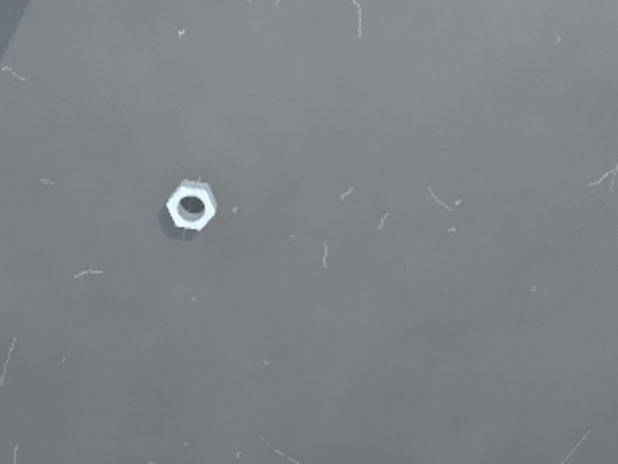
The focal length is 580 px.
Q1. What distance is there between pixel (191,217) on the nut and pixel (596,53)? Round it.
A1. 16 cm

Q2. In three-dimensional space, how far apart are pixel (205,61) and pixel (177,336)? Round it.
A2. 12 cm

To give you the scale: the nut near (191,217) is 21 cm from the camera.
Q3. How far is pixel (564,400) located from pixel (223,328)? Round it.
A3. 15 cm

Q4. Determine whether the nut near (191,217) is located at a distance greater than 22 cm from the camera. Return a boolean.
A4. false

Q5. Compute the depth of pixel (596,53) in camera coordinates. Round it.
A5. 20 cm

